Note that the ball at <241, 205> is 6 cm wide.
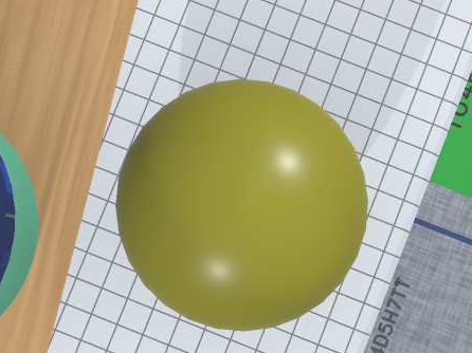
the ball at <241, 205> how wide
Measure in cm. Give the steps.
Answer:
Real size = 6.0 cm (as stated)
So the width is 6.0 cm.
